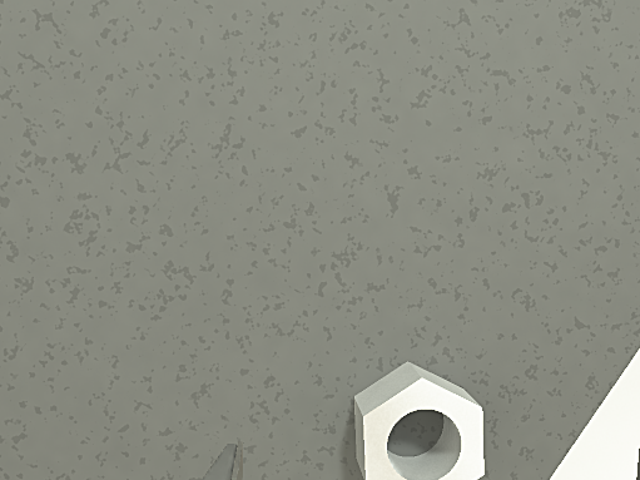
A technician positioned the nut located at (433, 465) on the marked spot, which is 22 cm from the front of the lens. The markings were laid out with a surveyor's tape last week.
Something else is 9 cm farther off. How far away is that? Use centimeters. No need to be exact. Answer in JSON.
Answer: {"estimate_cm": 31}
